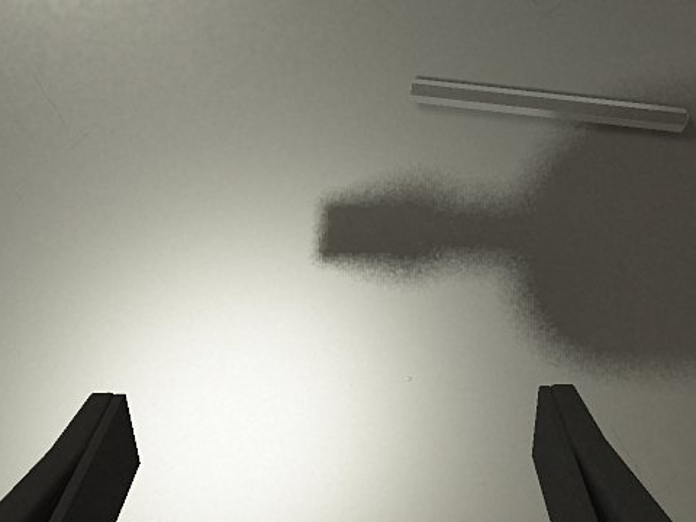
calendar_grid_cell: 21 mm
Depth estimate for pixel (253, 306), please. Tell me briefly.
246 mm or so.
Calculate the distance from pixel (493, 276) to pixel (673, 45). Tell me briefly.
They're about 90 mm apart.
